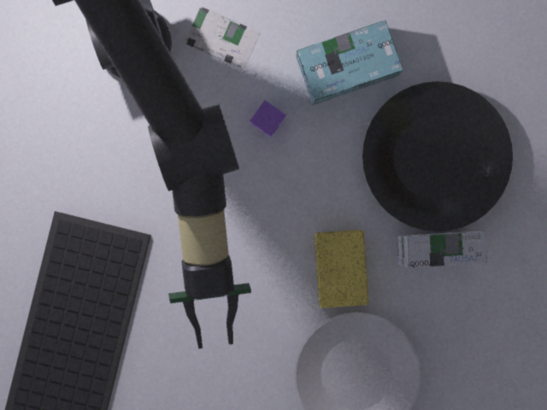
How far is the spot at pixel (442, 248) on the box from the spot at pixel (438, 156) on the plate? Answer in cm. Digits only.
21

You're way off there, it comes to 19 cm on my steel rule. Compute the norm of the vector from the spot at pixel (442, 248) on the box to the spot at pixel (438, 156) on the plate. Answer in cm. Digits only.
19

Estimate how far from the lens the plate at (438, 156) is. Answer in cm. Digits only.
188

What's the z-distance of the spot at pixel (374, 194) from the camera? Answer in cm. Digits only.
186

